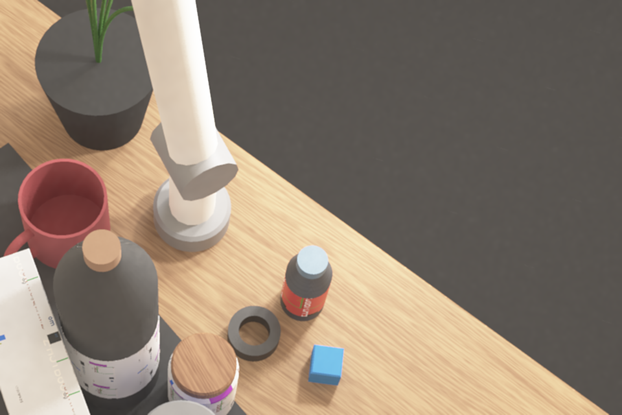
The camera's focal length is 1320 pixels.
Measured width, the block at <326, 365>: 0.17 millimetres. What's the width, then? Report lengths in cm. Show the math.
0.17 millimetres can't be right, so I'll go by the picture.
Distance ≈ 132.1 cm
Edge pixels: (310, 363), (341, 367)
Size in pixels = √((341 - 310)² + (367 - 363)²) = 31 px
True size = distance × size in pixels / focal length = 132.1 × 31 / 1320 = 3.1 cm
